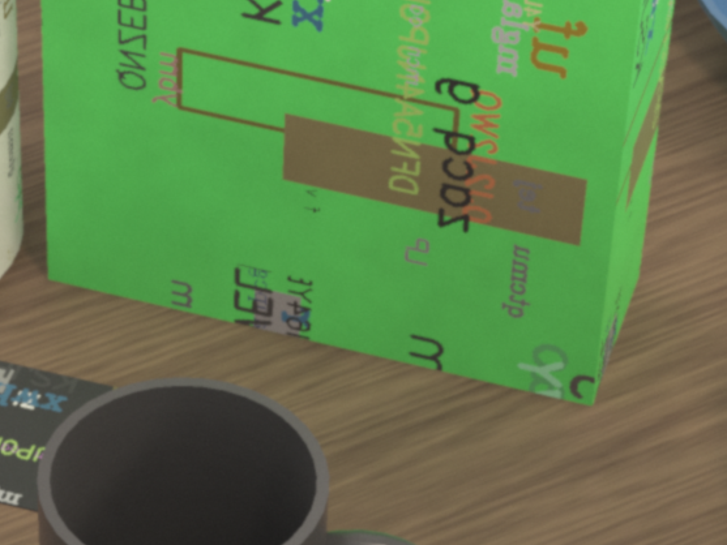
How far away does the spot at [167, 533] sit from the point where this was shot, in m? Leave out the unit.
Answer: 0.924
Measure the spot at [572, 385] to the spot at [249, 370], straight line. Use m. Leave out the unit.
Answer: 0.094
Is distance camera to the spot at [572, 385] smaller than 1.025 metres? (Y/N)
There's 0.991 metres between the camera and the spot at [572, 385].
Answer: Y
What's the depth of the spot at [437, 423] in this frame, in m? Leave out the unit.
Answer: 0.988
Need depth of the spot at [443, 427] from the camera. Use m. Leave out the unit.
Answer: 0.987
